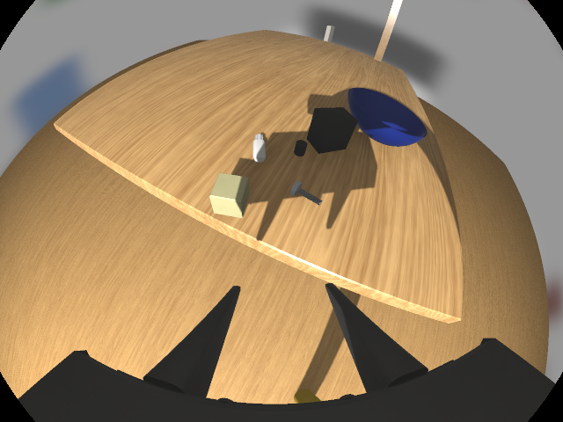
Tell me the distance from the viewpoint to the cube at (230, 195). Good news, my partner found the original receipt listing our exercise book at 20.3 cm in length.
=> around 20.1 cm
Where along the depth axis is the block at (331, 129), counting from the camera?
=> around 27.1 cm
